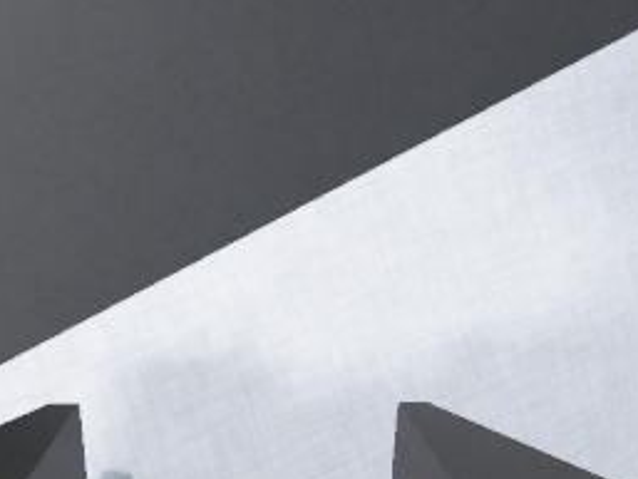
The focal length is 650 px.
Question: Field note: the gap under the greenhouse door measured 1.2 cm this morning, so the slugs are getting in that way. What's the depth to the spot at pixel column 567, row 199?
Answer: 19.7 cm

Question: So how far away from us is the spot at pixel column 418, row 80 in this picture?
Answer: 18 cm

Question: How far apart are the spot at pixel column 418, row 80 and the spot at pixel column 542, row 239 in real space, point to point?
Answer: 5.8 cm

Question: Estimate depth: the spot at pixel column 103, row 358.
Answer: 15.1 cm

